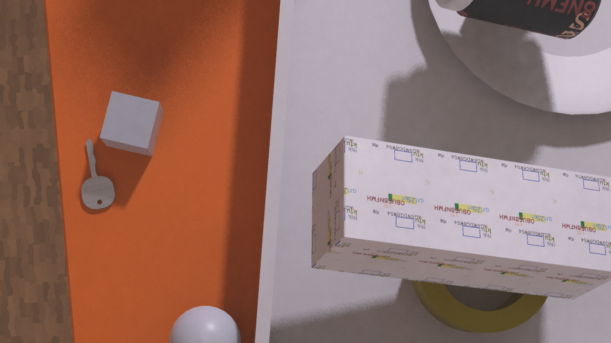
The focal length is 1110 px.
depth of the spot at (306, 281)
36 in
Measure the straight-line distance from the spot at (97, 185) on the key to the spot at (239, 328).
6.6 in
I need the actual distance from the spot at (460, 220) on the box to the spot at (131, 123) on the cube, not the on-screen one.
11.2 in
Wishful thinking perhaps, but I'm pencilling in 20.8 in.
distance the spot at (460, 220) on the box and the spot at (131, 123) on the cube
11.2 in
